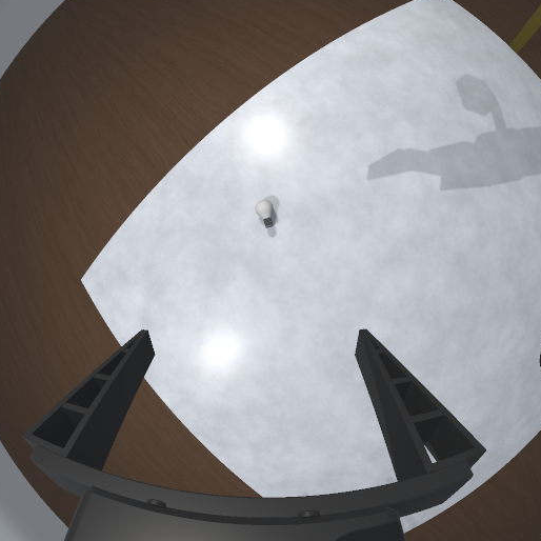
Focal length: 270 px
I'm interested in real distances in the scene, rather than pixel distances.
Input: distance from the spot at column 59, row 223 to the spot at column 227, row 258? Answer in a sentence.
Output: My estimate is 157.2 cm.
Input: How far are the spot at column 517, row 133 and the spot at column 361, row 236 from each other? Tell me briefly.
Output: roughly 38.7 cm
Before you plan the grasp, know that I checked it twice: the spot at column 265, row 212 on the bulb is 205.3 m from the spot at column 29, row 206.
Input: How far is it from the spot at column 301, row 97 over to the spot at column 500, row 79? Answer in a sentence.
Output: I get 42.4 cm.
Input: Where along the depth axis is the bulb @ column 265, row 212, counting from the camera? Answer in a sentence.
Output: Its depth is about 35.6 cm.
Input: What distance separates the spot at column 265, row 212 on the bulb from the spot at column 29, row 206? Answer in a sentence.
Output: About 205.3 cm, going by the photo. Is 205.3 m a typo?
